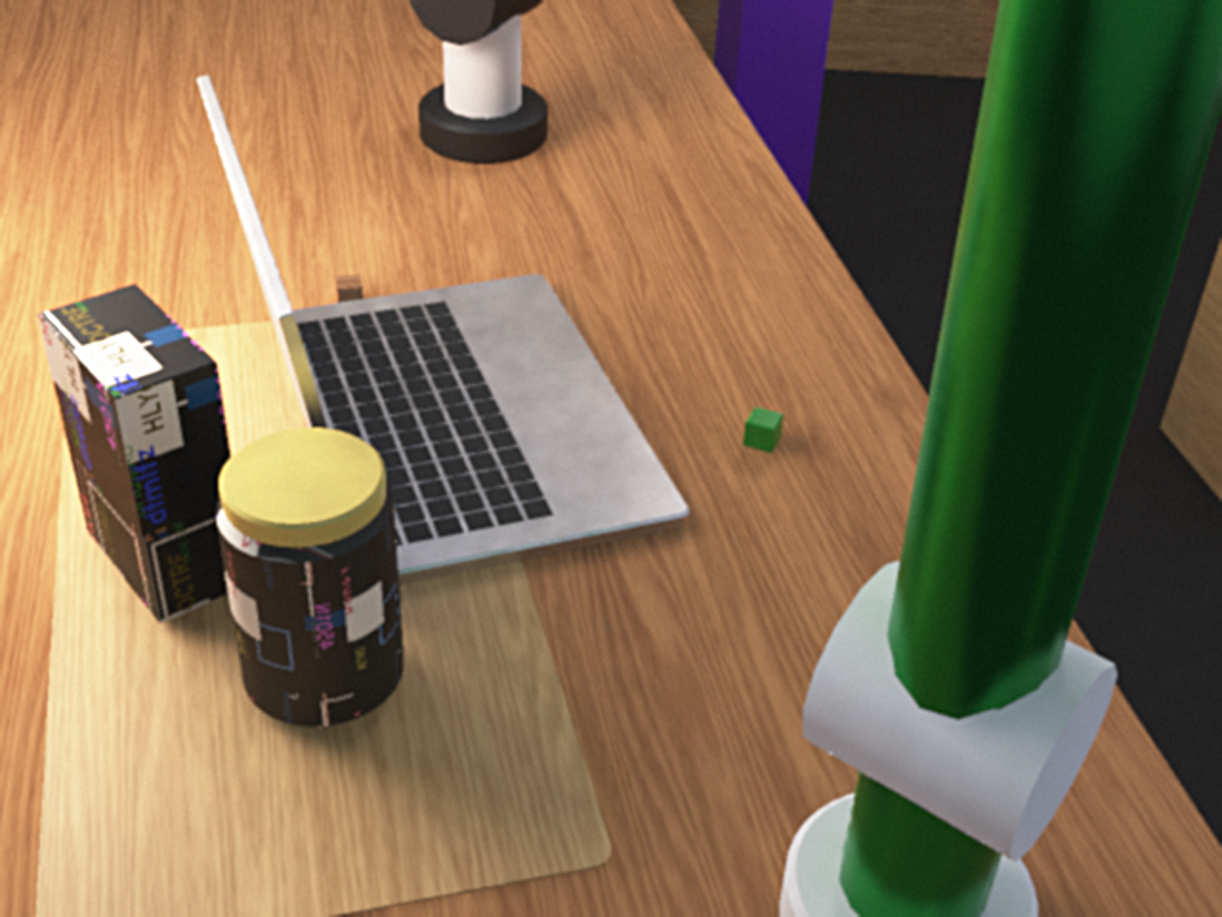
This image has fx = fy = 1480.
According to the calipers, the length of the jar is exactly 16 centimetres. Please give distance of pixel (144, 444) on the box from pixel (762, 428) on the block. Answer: 42 centimetres
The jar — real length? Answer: 16 centimetres
